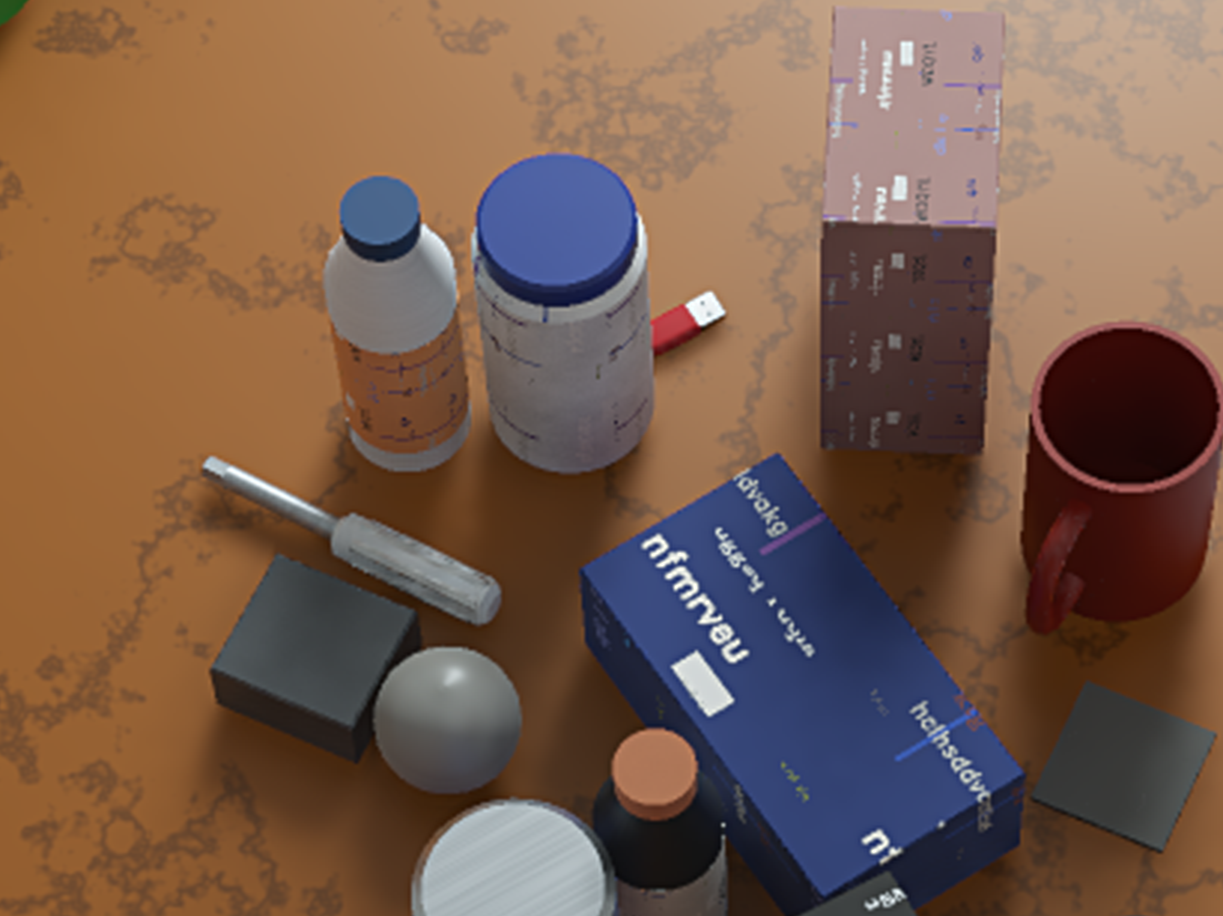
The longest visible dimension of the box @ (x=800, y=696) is 0.18 metres.
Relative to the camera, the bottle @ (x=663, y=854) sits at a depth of 1.83 metres.
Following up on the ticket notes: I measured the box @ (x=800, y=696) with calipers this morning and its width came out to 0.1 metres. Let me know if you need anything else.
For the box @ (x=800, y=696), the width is 0.1 metres.
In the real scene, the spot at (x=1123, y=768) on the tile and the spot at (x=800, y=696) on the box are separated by 0.15 metres, point to point.
